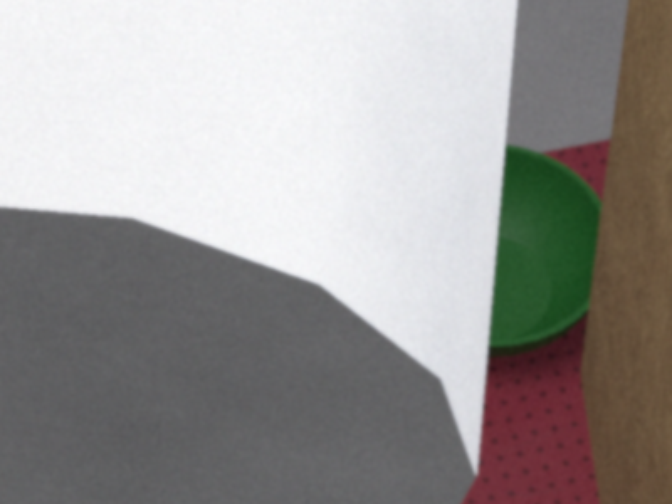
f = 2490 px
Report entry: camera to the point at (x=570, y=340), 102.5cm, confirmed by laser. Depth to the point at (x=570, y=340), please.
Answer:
102.5cm
